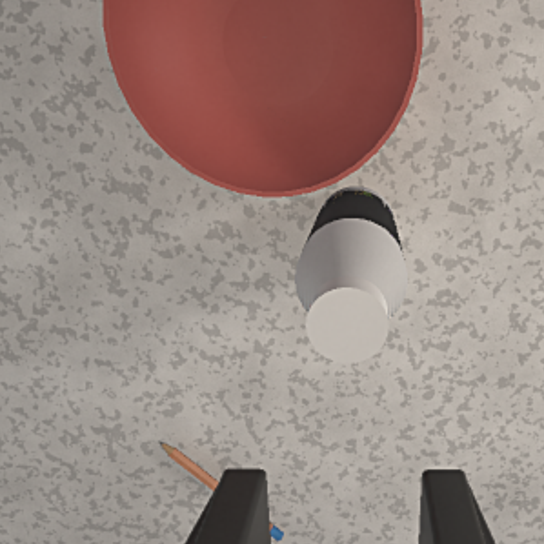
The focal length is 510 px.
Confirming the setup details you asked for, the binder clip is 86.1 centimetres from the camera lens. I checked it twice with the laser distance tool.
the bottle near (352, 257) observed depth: 20.1 centimetres.
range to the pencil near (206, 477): 41 centimetres.
